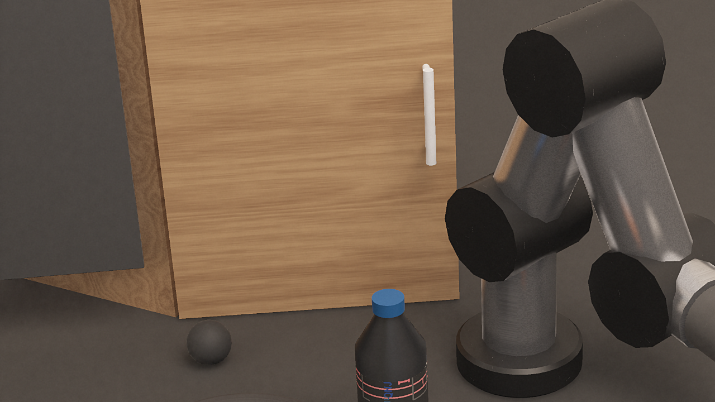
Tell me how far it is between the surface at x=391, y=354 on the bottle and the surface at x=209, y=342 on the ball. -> 0.28 m
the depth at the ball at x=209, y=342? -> 1.64 m
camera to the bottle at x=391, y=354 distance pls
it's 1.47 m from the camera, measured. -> 1.47 m
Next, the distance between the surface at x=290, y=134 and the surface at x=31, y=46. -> 0.29 m
